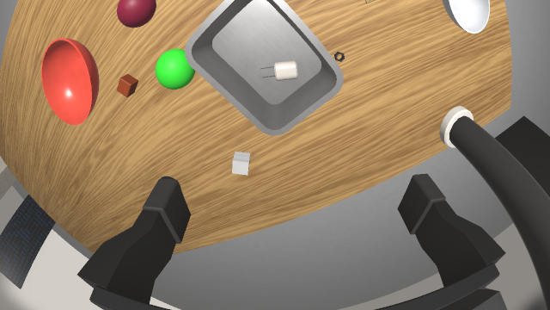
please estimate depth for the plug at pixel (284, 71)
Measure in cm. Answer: In camera coordinates, the plug at pixel (284, 71) has a depth of 25.8 cm.
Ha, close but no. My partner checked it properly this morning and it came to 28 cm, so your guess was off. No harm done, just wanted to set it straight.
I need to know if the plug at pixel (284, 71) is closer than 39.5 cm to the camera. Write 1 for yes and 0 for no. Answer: 1
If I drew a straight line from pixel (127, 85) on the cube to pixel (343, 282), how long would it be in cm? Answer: Taking depth into account, pixel (127, 85) on the cube and pixel (343, 282) are 317 cm apart.
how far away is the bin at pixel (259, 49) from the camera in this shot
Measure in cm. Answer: The camera is separated from the bin at pixel (259, 49) by 28.4 cm.
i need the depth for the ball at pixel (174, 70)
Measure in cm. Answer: In camera coordinates, the ball at pixel (174, 70) has a depth of 24.4 cm.
